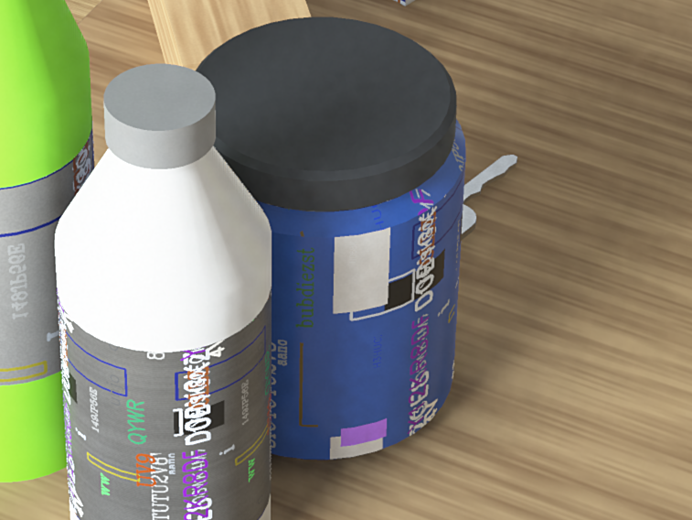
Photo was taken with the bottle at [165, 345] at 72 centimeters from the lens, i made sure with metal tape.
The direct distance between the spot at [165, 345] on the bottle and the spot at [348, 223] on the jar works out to 6.5 centimeters.
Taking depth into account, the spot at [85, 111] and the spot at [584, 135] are 22.4 centimeters apart.
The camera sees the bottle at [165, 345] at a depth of 72 centimeters.
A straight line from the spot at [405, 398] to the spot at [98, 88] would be 18.9 centimeters long.
